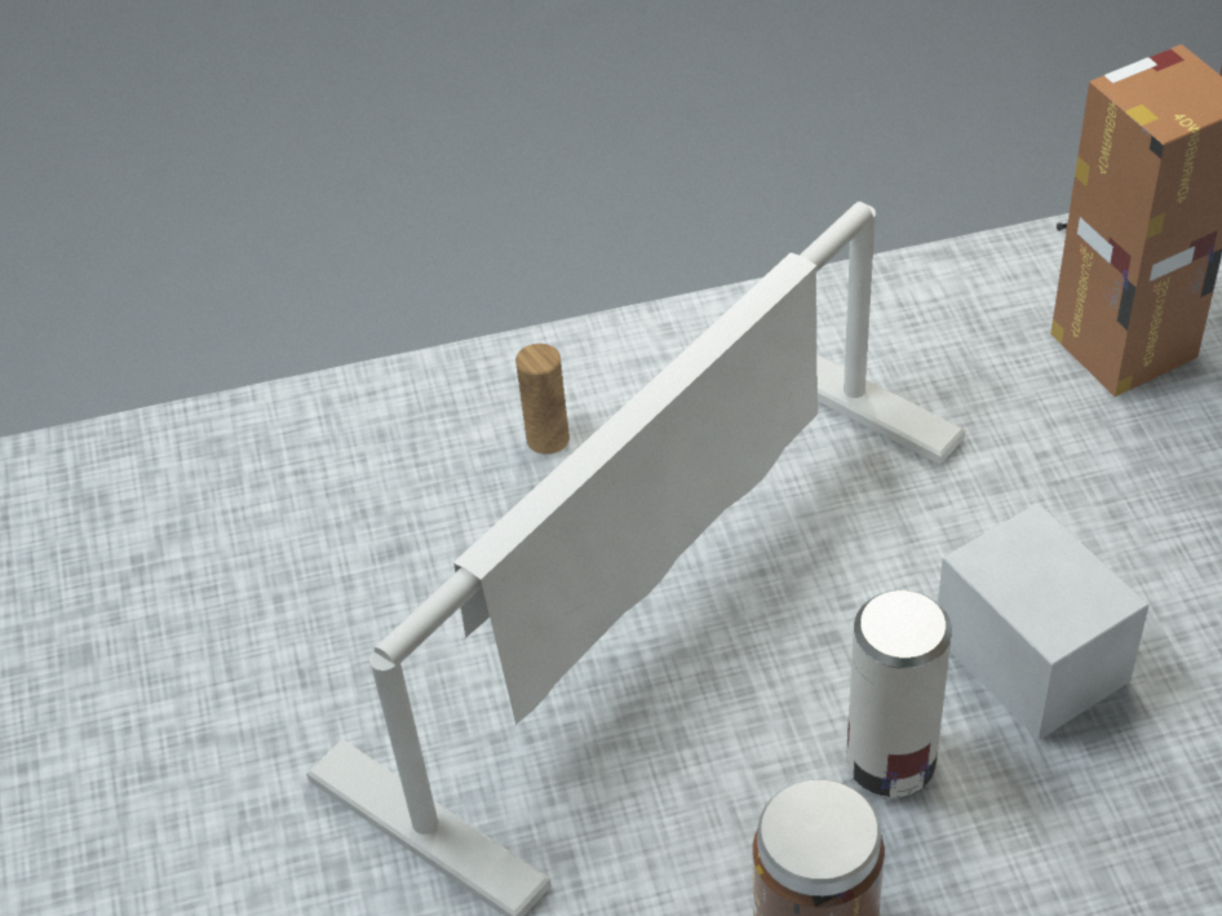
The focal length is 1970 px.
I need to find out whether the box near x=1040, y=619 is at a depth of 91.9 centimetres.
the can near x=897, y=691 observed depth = 106 centimetres
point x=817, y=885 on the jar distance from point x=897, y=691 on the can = 13.1 centimetres
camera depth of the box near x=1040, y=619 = 113.3 centimetres
